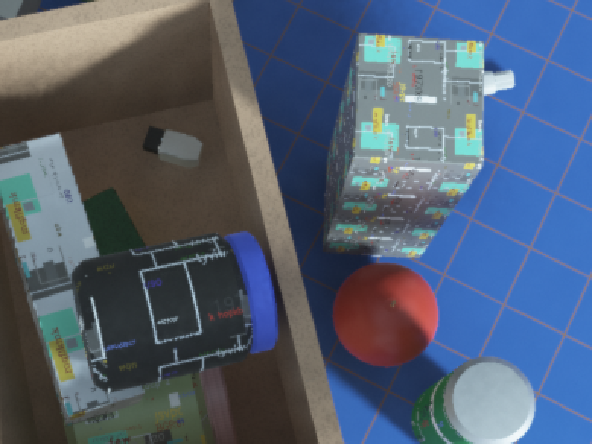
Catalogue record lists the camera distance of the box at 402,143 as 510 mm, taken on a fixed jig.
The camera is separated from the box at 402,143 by 510 mm.
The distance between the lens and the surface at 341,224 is 618 mm.
